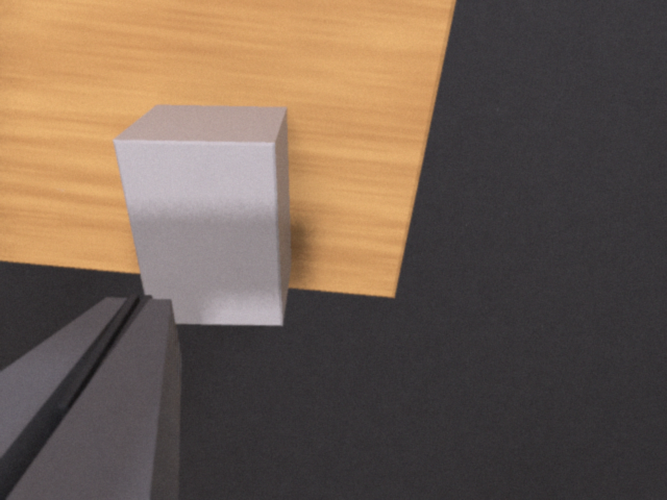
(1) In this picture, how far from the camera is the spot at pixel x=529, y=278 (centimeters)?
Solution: 100.7
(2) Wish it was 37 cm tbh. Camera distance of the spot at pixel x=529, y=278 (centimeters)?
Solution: 100.7
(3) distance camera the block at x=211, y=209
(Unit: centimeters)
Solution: 18.2
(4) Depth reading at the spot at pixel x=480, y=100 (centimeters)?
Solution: 83.3
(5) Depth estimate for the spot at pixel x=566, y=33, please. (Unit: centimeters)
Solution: 78.2
